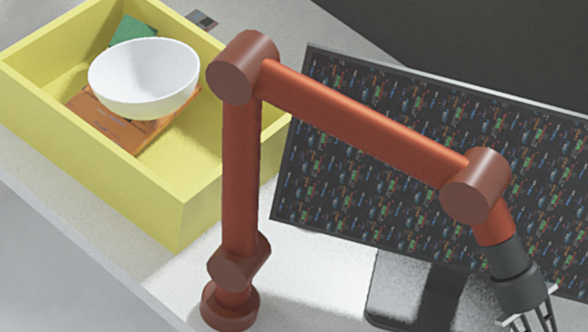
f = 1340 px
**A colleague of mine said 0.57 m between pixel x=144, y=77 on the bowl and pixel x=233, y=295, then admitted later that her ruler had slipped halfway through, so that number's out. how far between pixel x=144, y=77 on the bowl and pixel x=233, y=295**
Close to 0.44 m.

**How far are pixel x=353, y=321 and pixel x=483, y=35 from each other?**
It's about 0.56 m.

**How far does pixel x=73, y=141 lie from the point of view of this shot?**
Roughly 2.02 m.

